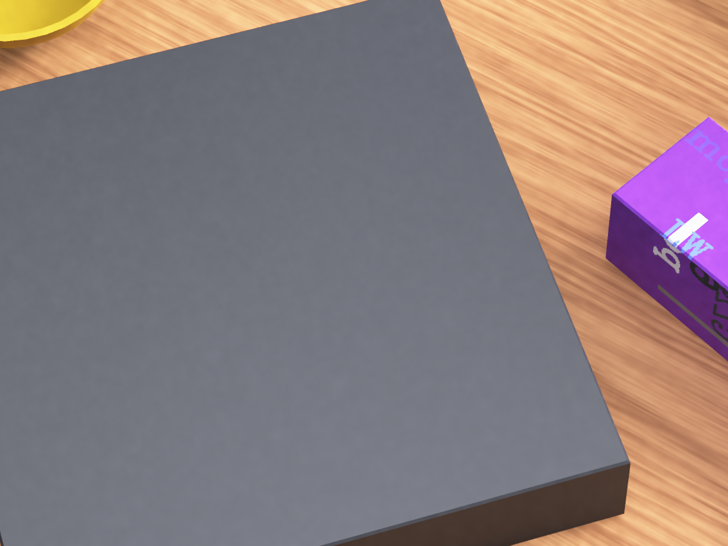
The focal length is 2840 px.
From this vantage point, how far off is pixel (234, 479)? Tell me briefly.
Roughly 87 centimetres.
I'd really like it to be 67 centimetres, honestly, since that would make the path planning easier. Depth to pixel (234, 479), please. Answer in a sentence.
I'd say 87 centimetres.
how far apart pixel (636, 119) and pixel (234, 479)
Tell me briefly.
roughly 21 centimetres
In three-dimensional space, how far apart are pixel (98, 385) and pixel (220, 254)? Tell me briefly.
Somewhere around 6 centimetres.
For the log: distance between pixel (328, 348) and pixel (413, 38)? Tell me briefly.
13 centimetres
